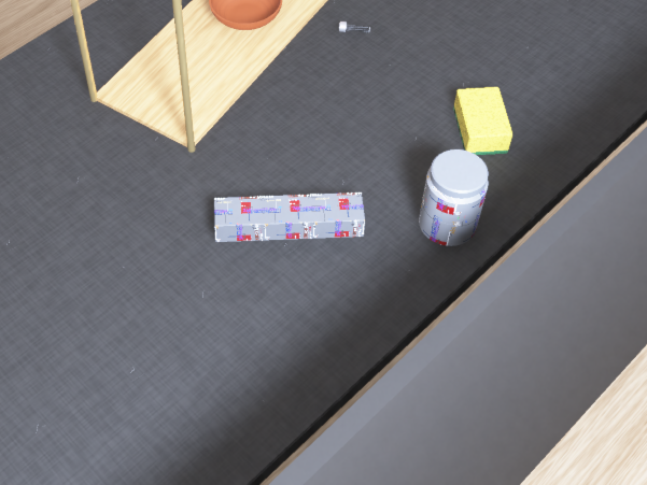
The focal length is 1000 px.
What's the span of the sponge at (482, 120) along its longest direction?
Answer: 0.09 m
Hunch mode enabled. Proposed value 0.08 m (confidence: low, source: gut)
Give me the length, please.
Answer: 0.09 m
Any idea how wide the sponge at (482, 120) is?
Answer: 0.06 m
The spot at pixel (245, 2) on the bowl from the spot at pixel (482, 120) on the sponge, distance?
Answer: 0.42 m
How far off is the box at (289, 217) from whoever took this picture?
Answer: 1.25 m
